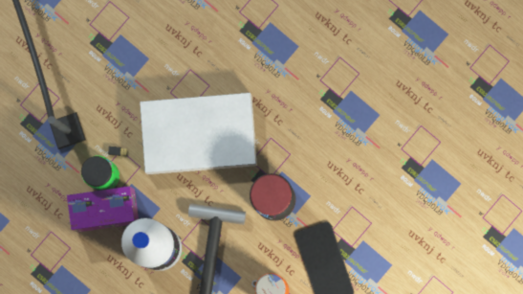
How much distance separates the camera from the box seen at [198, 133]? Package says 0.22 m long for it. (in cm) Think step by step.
Actual size = 22.0 cm, as given
Opposite edges: (142, 138), (254, 129)
Size in pixels = √((254 − 142)² + (138 − 129)²) = 112 px
Focal length ≈ 2060 px
Depth = focal length × actual size ÷ size in pixels = 2060 × 22.0 ÷ 112 = 404.6 cm
